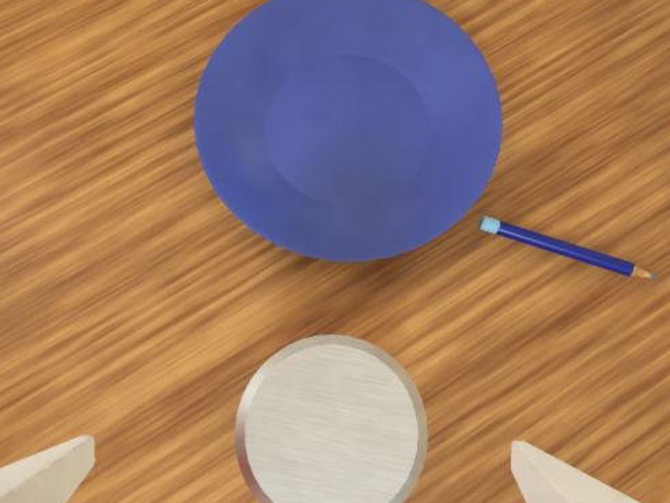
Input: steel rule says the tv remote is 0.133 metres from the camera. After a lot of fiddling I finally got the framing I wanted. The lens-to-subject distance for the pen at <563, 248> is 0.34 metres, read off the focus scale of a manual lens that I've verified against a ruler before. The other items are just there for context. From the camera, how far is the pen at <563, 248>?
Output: Based on your figure, 0.34 metres.
